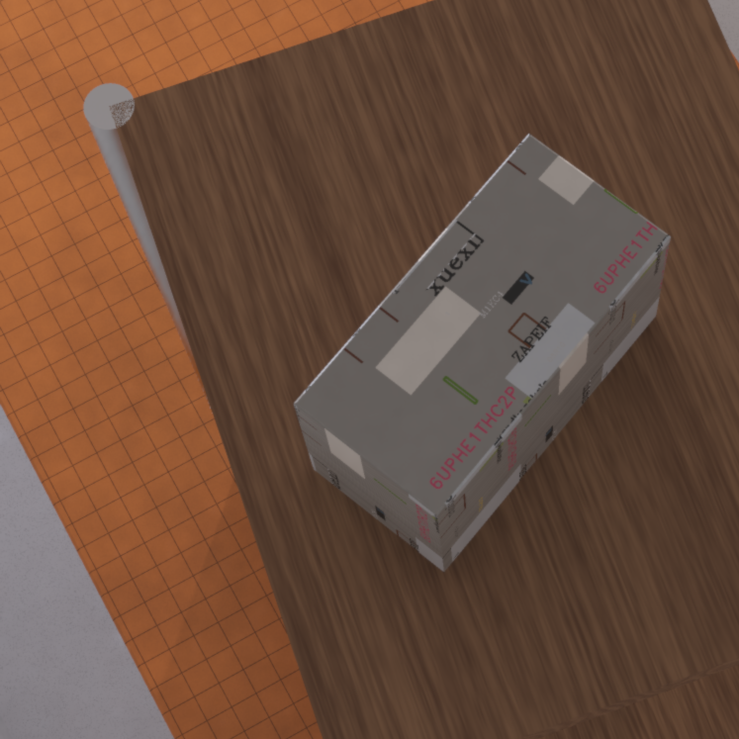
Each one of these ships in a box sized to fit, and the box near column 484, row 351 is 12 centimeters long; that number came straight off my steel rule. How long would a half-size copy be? That comes to 6 centimeters.
